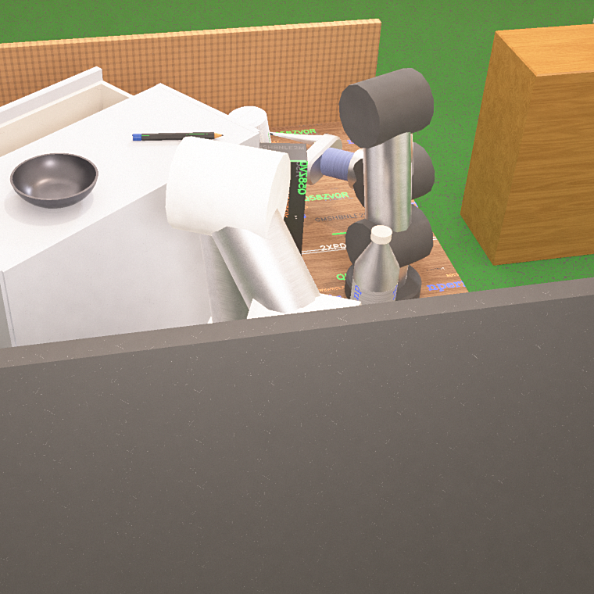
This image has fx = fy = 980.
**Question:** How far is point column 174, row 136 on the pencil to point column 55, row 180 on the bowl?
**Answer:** 18.5 cm

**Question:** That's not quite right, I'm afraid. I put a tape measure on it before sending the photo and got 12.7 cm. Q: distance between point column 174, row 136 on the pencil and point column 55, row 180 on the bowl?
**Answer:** 12.7 cm

